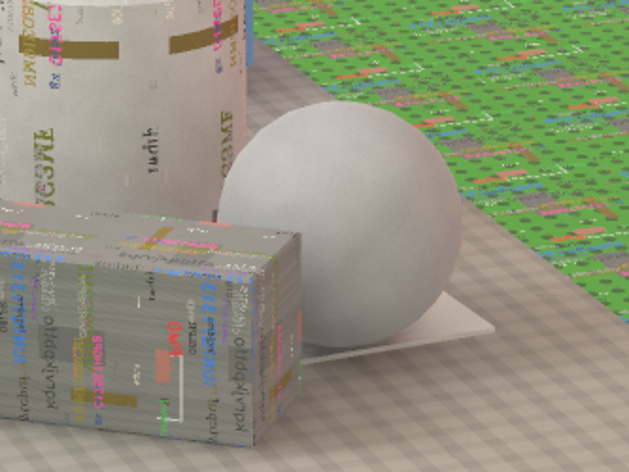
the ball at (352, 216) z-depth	1.099 meters
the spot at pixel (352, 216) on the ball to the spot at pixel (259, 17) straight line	2.982 meters
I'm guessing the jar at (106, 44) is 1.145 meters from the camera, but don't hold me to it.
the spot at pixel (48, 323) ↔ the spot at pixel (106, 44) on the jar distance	0.121 meters
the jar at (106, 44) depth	1.168 meters
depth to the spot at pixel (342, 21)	4.061 meters
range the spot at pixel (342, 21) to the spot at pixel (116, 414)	2.995 meters
